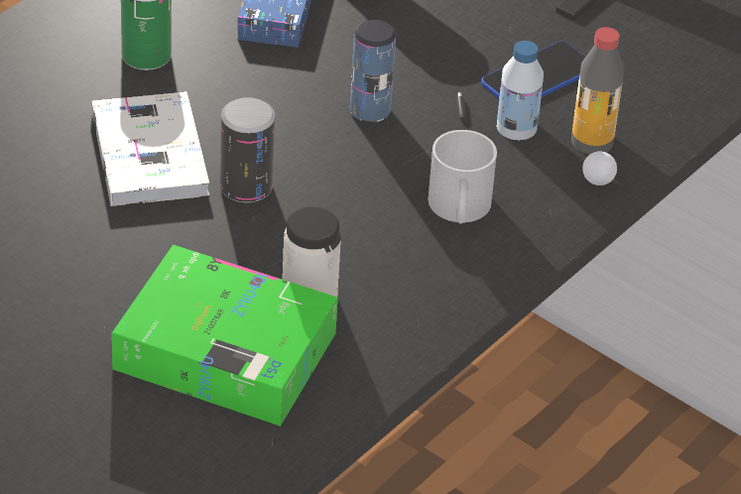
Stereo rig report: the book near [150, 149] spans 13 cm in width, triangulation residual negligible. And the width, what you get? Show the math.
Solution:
Real span = 13.0 cm (your figure)
No estimate is needed, so the answer is 13.0 cm.
